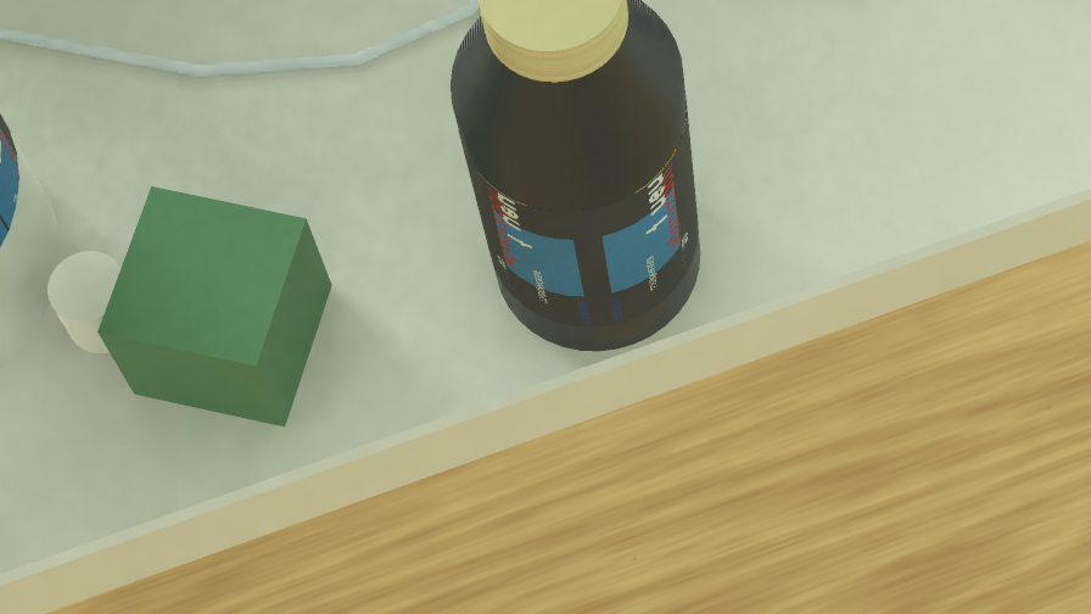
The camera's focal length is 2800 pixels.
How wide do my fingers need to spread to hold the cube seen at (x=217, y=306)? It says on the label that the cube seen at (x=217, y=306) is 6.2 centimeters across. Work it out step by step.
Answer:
Actual size ≈ 6.2 cm (your figure)
No estimate is needed, so the answer is 6.2 cm.
